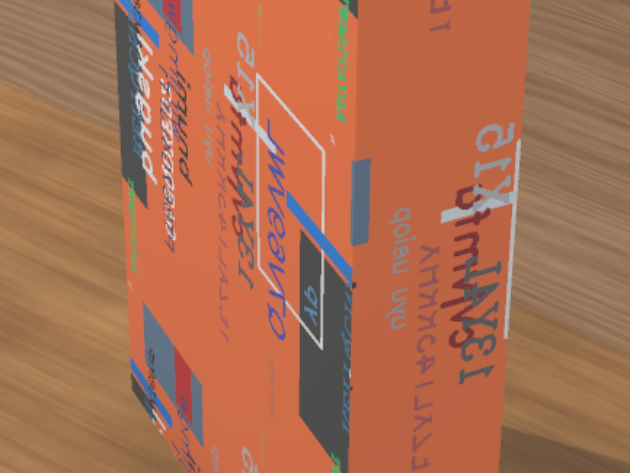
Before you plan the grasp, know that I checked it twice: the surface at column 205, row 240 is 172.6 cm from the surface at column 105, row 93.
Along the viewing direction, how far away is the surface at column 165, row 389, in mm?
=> Depth: 1043 mm.
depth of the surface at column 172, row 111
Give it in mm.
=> 942 mm.
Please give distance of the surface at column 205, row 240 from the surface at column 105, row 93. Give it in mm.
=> Based on your figure, 1726 mm.
